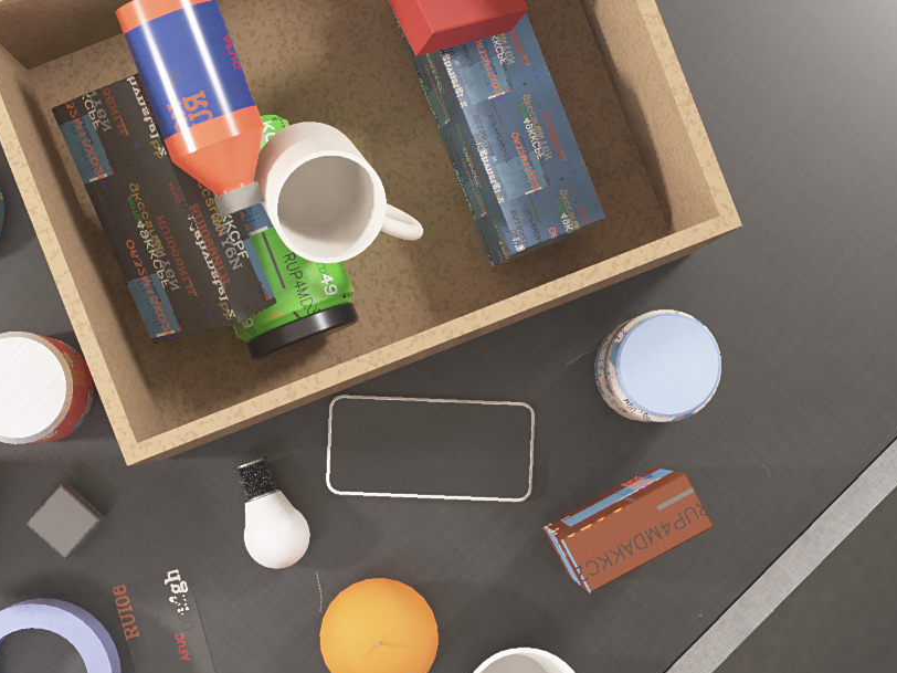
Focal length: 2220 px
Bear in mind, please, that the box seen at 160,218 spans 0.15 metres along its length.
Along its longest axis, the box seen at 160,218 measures 0.15 metres.
